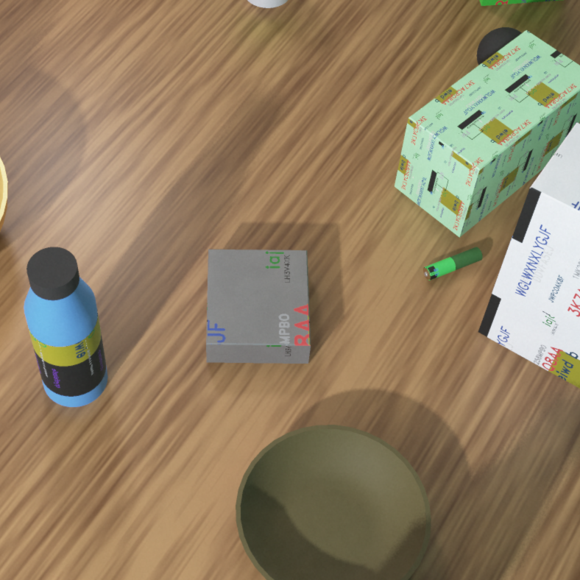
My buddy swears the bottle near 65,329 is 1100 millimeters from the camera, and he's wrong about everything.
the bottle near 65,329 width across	43 millimeters
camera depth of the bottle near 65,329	697 millimeters
